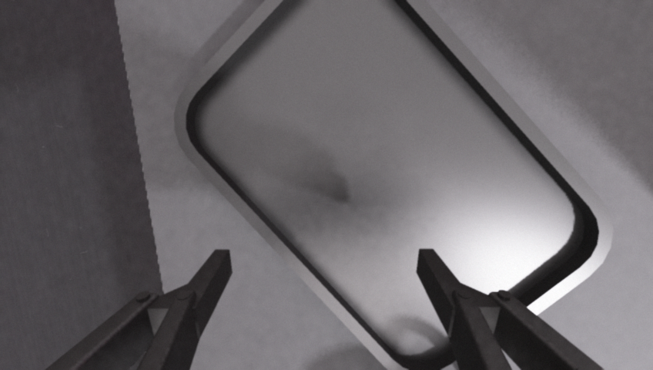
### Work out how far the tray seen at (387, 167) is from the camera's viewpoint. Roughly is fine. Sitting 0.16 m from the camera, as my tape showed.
The tray seen at (387, 167) sits 0.16 m from the camera.

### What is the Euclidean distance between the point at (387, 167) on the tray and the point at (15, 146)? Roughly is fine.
In the real scene, the point at (387, 167) on the tray and the point at (15, 146) are separated by 0.42 m, point to point.

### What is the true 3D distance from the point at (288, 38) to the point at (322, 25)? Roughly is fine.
Measured in 3D, the distance from the point at (288, 38) to the point at (322, 25) is 0.02 m.

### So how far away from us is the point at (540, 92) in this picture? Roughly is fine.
The range from the camera to the point at (540, 92) is 0.15 m.

